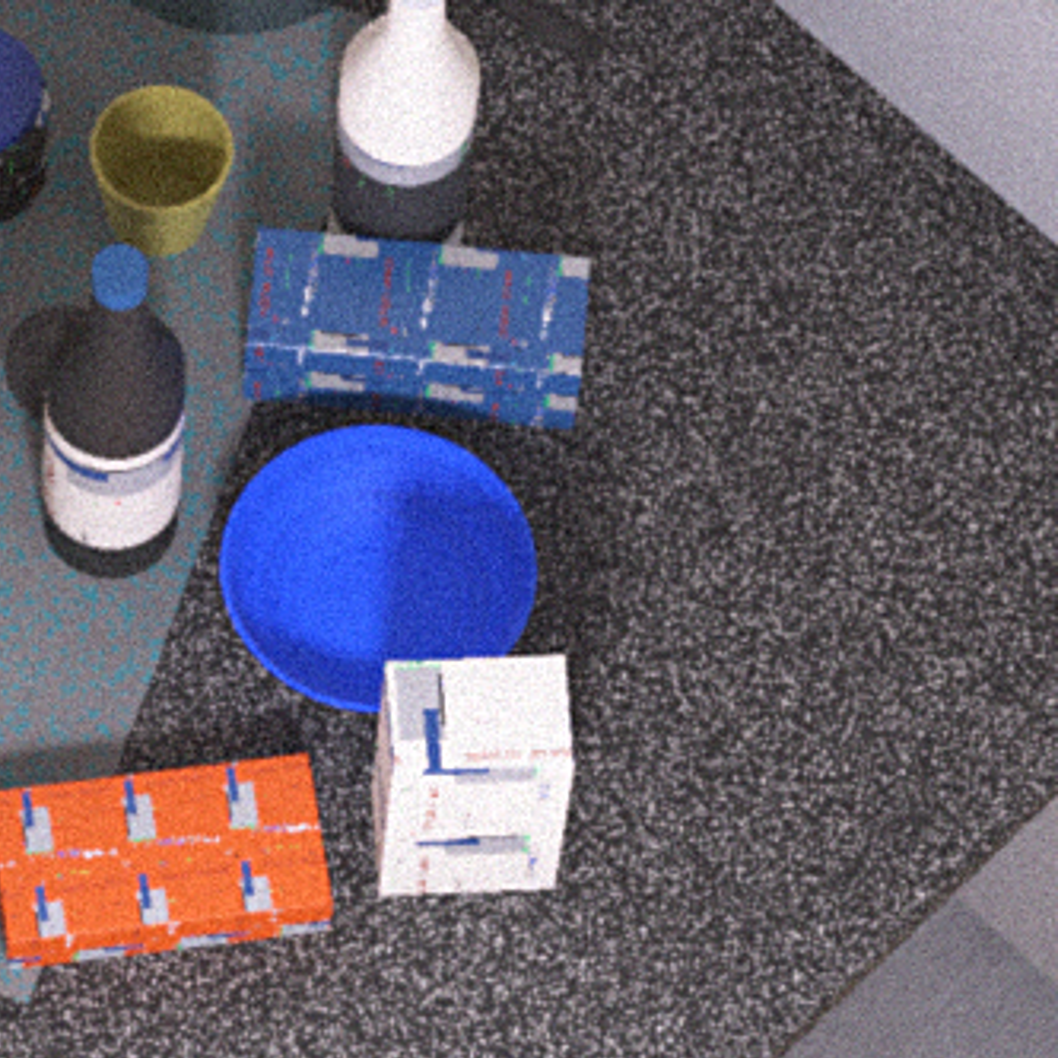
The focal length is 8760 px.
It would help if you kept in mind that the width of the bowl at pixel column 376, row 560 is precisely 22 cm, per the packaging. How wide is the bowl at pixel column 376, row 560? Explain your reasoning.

True size = 22.0 cm (given)
No estimate is needed, so the answer is 22.0 cm.
